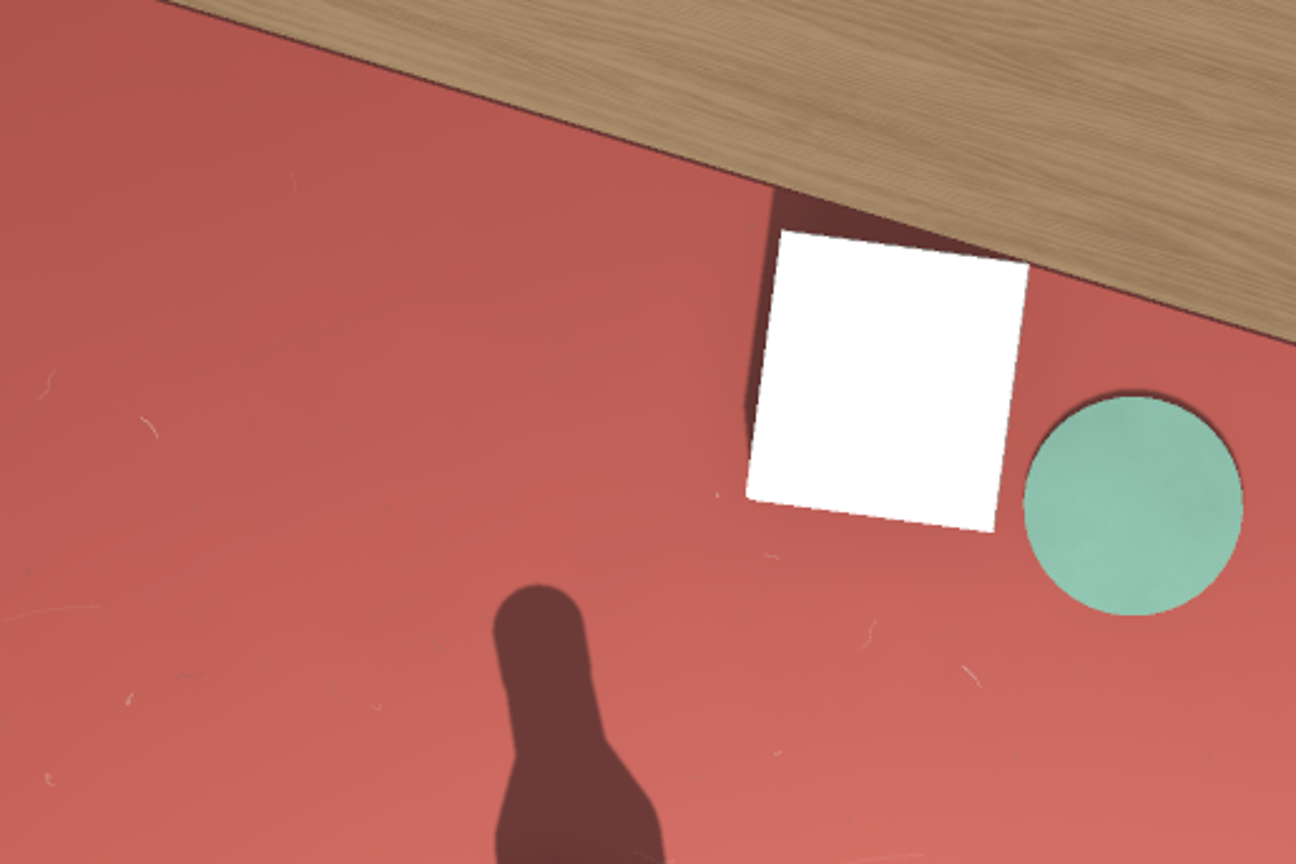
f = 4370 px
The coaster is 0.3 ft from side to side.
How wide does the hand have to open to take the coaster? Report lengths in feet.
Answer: 0.3 ft
